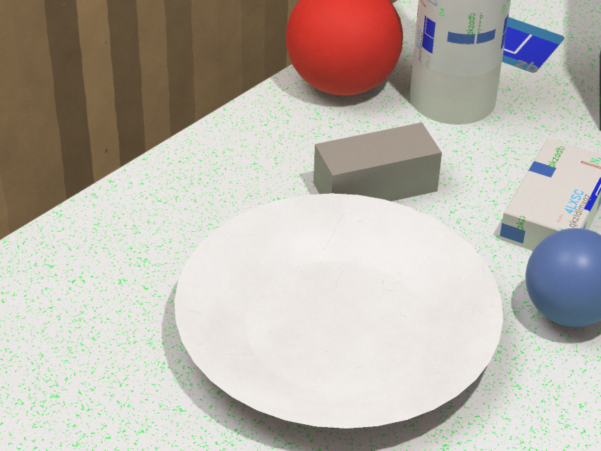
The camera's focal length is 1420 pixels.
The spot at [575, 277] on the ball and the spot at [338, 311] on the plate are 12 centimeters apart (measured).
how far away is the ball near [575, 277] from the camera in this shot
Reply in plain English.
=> Depth: 68.6 centimeters.
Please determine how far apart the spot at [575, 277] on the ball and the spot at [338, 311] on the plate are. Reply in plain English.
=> 12 centimeters
